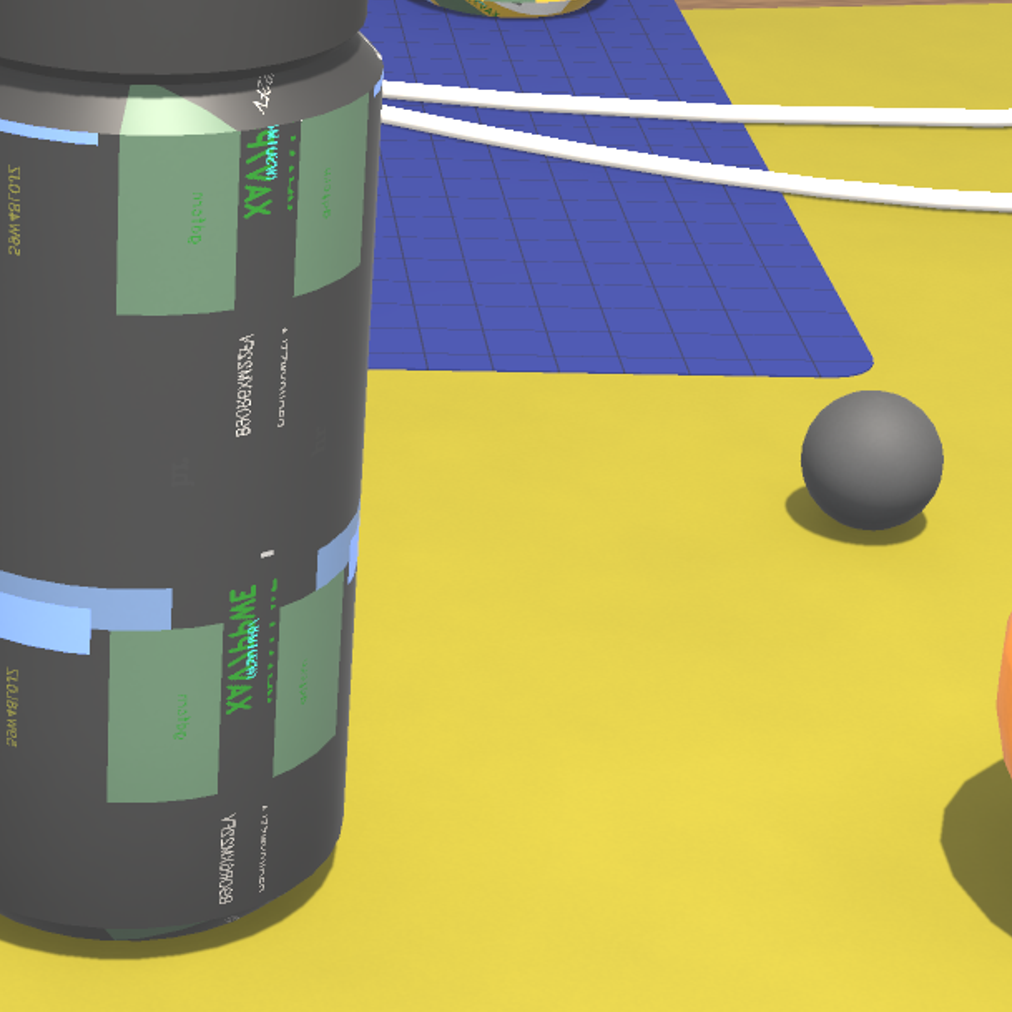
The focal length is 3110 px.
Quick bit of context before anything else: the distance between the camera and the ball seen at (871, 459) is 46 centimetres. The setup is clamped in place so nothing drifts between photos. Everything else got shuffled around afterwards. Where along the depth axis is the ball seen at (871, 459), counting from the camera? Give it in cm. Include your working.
Depth ≈ 46.0 cm (from the question)
So the depth is 46.0 cm.
